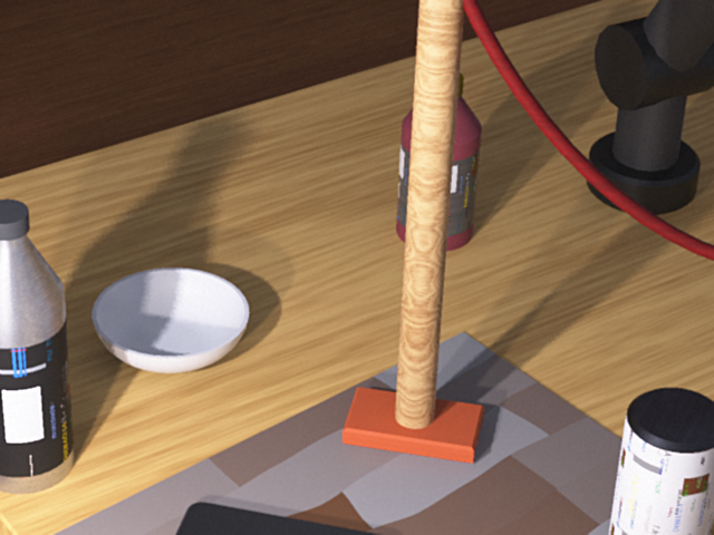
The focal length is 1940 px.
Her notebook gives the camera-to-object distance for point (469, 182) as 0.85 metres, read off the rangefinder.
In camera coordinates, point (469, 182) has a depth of 0.85 metres.
